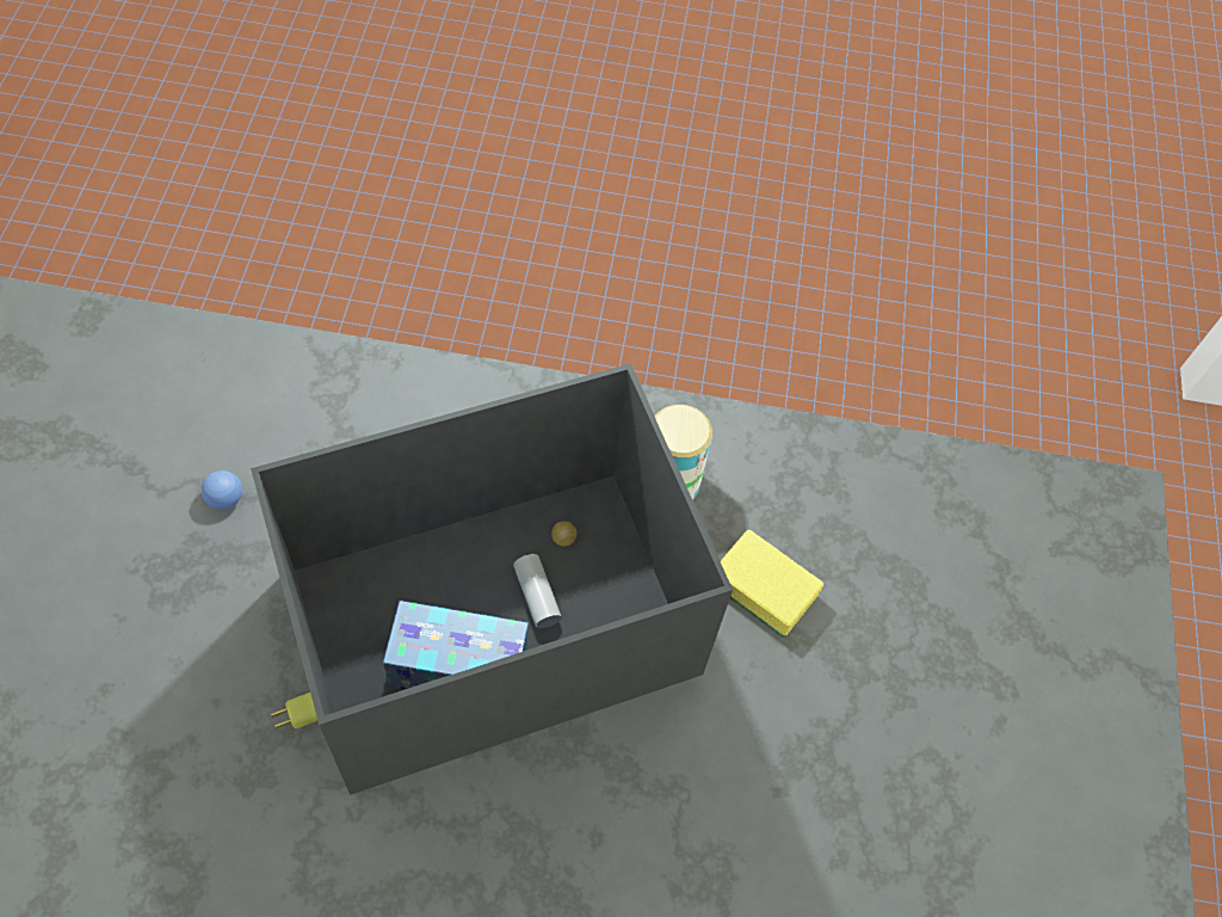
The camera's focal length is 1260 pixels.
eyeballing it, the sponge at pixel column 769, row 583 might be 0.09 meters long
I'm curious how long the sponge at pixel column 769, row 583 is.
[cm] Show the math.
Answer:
Distance from the camera: about 135.0 cm
Edge pixels: (726, 554), (804, 611)
Span in the image = sqrt((804 - 726)^2 + (611 - 554)^2) = 97 px
True span = distance from the camera * span in the image / focal length = 135.0 * 97 / 1260 = 10.4 cm
